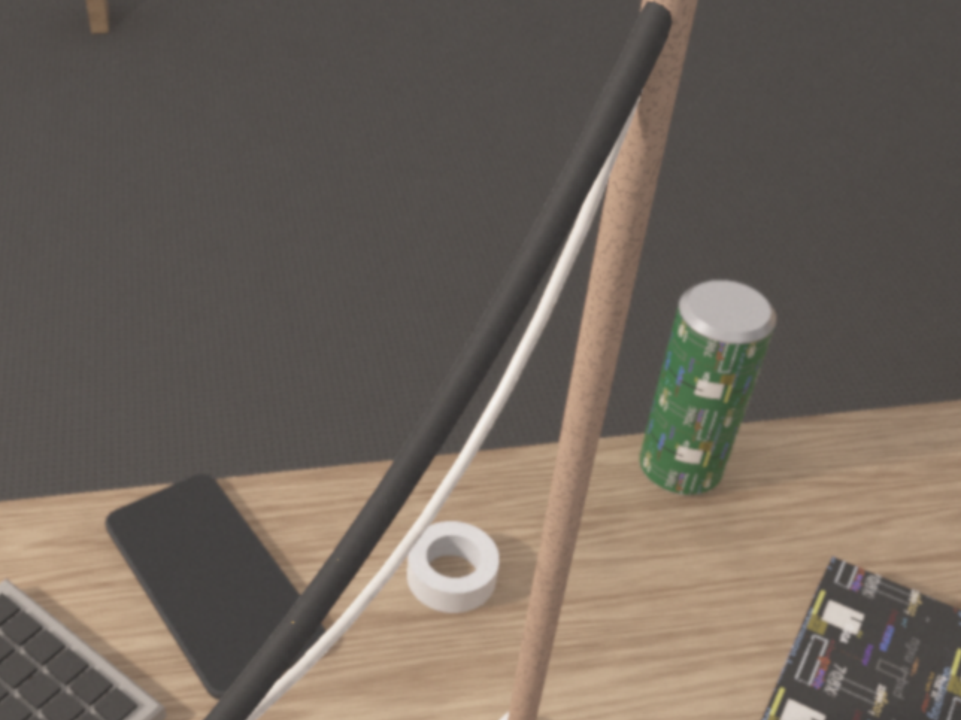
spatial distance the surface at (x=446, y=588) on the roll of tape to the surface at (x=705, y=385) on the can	7 inches
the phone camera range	26 inches
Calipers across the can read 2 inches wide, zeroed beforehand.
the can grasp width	2 inches
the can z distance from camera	26 inches
